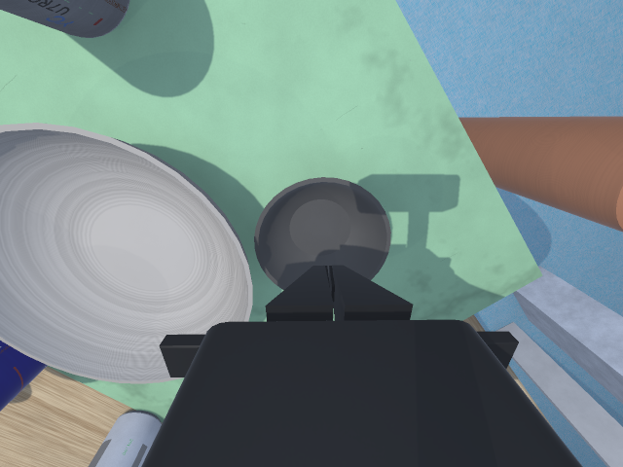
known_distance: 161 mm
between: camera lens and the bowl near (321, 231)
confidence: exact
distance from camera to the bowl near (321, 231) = 161 mm.
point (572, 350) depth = 757 mm.
